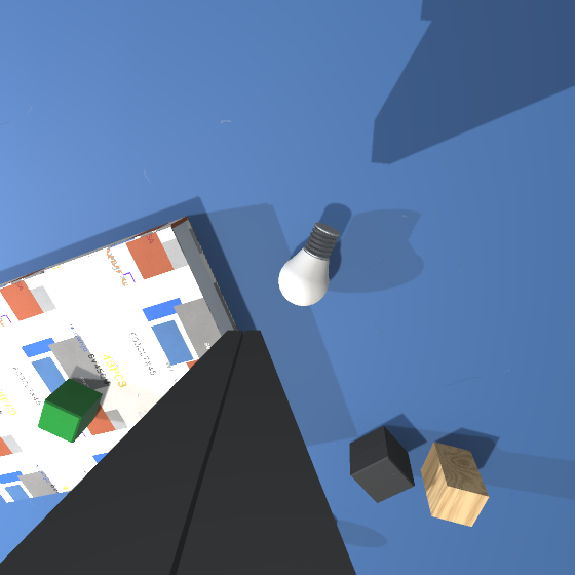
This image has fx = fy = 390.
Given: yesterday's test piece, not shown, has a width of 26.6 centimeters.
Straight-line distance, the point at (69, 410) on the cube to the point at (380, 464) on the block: 17.6 centimeters.
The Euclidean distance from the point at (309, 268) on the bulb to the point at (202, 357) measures 10.8 centimeters.
